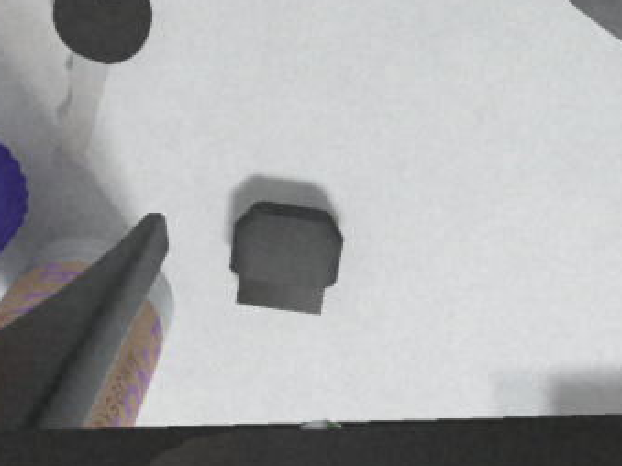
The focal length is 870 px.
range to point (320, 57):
8 inches
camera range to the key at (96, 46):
8 inches
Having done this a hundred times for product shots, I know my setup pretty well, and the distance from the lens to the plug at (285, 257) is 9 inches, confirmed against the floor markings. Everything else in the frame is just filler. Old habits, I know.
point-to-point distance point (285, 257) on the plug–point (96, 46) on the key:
3 inches
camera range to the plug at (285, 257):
9 inches
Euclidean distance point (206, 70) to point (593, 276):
5 inches
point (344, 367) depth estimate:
10 inches
